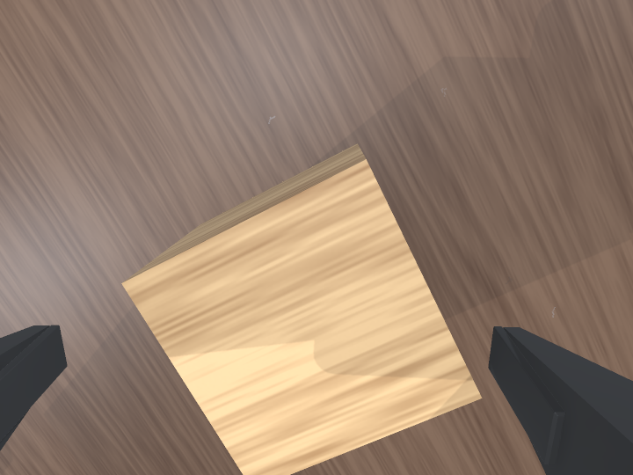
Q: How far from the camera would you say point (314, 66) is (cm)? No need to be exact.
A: 14 centimeters or so.
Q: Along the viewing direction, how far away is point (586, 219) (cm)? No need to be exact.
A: It's 15 centimeters away.
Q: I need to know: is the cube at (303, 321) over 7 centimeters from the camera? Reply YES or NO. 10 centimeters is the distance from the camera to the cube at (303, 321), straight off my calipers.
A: YES.
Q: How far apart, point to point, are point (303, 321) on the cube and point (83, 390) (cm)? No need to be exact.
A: 12 centimeters
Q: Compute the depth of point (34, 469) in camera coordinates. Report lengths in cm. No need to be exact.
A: The depth is 19 centimeters.
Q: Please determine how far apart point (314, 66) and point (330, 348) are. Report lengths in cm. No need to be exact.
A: 9 centimeters
